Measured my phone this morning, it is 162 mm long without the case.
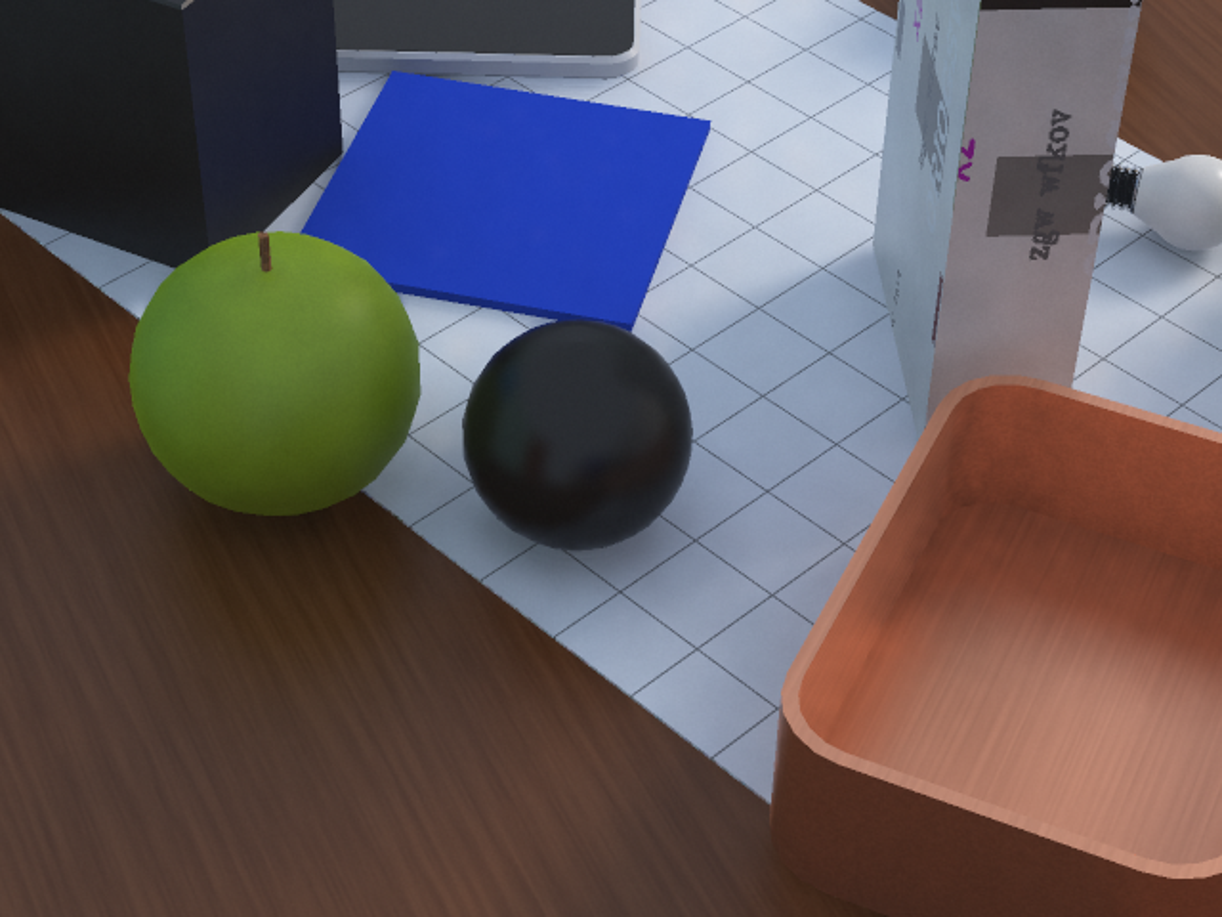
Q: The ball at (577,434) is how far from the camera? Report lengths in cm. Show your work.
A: True span: about 5.5 cm
Endpoints: (463, 434), (692, 434)
Span in pixels = 692 - 463 = 229 px
Focal length: about 2540 px
Distance from the camera = focal length * true span / span in pixels = 2540 * 5.5 / 229 = 61.0 cm
